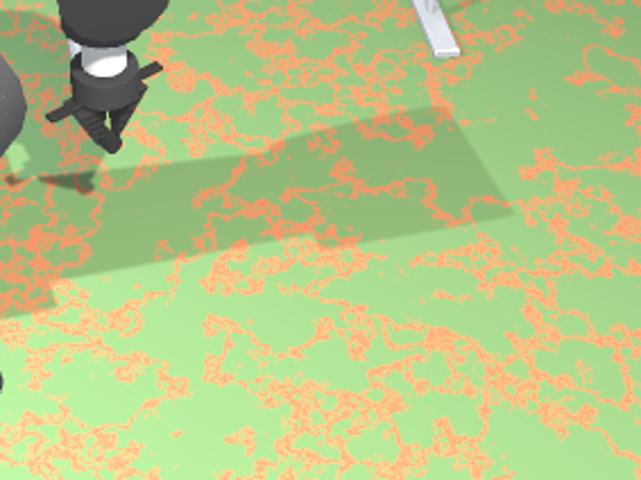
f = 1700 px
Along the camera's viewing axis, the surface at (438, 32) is 2.03 m out.
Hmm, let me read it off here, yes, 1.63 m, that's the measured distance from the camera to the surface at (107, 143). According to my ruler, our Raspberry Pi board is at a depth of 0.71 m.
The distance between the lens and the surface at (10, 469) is 1.52 m.
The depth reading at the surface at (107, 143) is 1.63 m.
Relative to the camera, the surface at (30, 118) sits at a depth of 1.87 m.
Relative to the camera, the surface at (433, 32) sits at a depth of 2.03 m.
